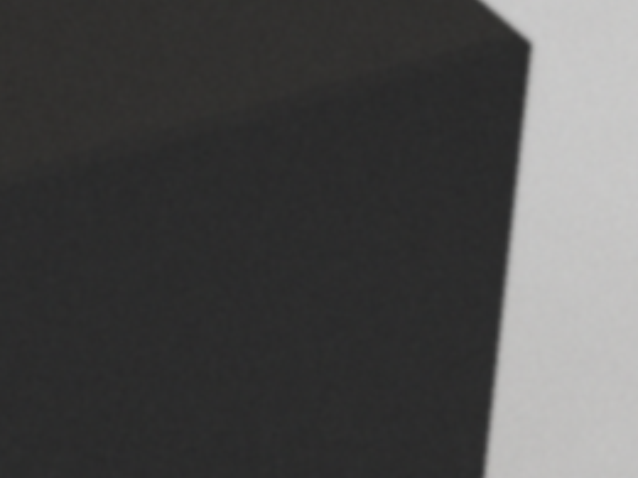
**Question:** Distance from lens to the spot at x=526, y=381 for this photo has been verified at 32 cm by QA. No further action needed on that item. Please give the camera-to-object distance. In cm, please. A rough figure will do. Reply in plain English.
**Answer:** The camera sees the spot at x=526, y=381 at a depth of 32 cm.

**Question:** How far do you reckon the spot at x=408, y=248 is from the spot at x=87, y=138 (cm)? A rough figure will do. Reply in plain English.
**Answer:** Taking depth into account, the spot at x=408, y=248 and the spot at x=87, y=138 are 3 cm apart.

